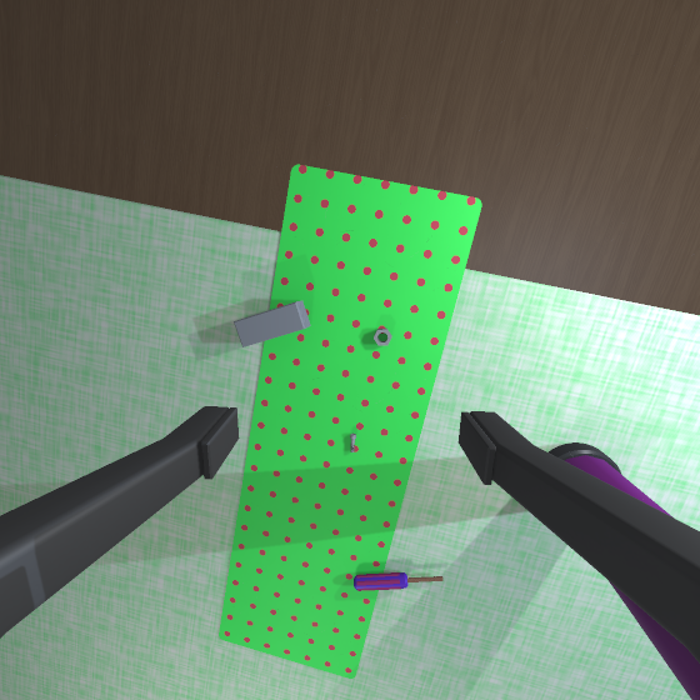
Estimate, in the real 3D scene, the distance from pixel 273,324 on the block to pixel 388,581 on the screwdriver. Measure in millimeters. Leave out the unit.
375
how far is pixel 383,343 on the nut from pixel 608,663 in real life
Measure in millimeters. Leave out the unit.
536
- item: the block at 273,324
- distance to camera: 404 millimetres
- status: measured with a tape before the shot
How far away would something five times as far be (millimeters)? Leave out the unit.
2020
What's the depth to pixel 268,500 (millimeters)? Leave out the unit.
485
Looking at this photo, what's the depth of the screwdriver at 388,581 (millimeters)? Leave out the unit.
466
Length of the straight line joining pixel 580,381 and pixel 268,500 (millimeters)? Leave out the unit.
430
